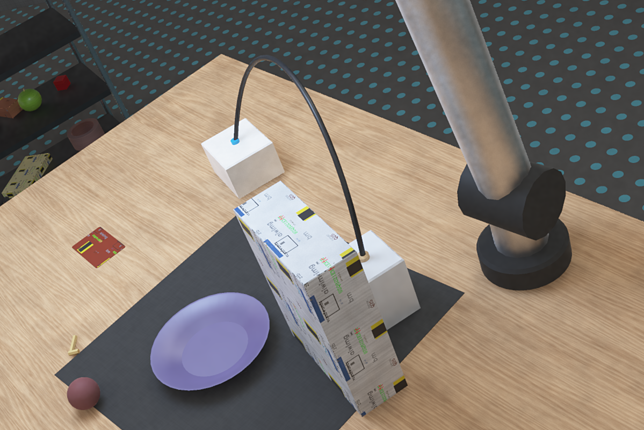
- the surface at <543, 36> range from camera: 260.5 cm.
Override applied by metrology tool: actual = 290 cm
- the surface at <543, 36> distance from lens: 290 cm.
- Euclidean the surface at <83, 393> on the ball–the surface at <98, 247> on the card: 36.4 cm.
